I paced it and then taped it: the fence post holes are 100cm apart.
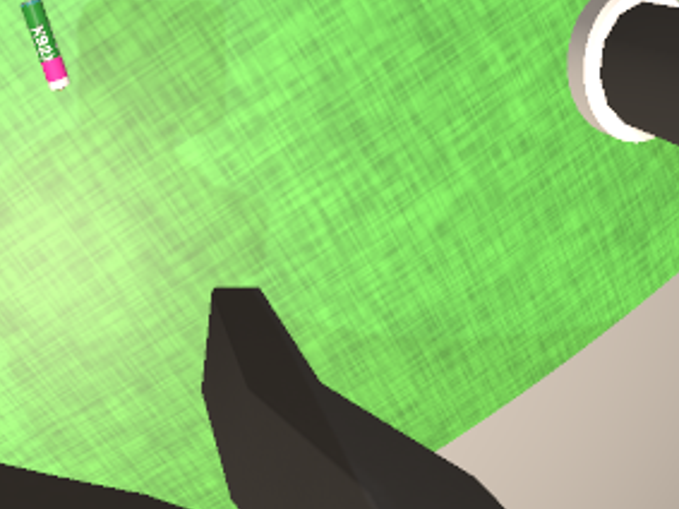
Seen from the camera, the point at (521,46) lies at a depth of 43cm.
